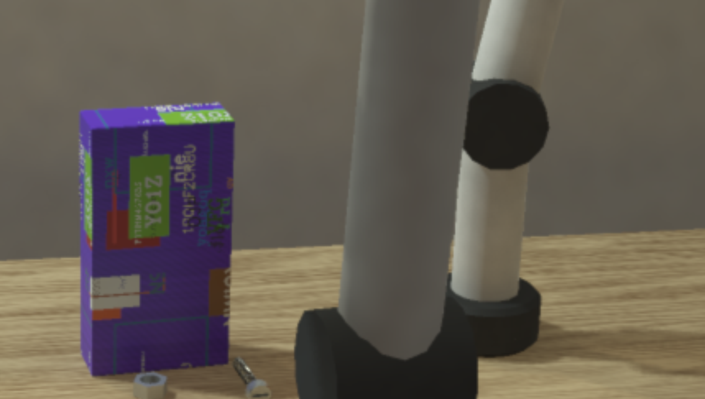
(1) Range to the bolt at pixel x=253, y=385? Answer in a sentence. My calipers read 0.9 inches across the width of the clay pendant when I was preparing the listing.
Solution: The camera sees the bolt at pixel x=253, y=385 at a depth of 50.1 inches.
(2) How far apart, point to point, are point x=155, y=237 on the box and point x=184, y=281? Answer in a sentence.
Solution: Point x=155, y=237 on the box and point x=184, y=281 are 1.5 inches apart.
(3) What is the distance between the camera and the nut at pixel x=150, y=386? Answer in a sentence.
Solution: The camera sees the nut at pixel x=150, y=386 at a depth of 50.1 inches.
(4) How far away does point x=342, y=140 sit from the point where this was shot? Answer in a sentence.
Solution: The z-distance from the camera to point x=342, y=140 is 66.4 inches.
